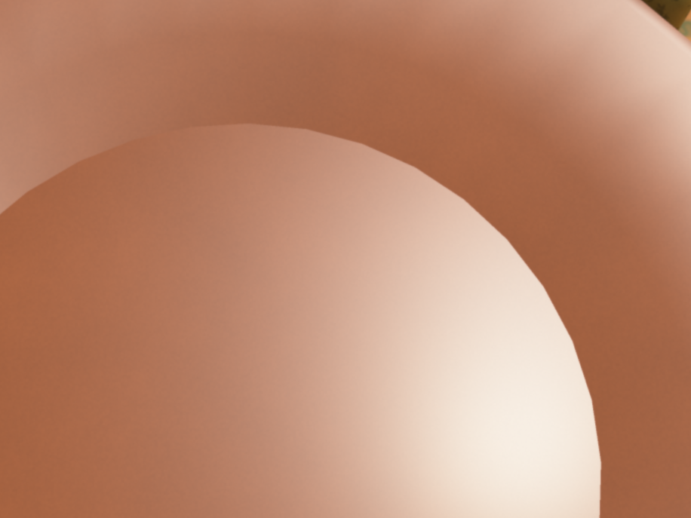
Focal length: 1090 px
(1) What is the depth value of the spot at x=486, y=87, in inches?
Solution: About 9.2 inches.
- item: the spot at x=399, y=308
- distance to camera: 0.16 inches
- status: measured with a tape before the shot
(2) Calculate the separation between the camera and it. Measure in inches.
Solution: That 0.16 inches doesn't fit this picture. I'd estimate 8.8 inches.
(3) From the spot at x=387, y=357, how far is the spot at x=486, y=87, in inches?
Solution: About 2.4 inches.
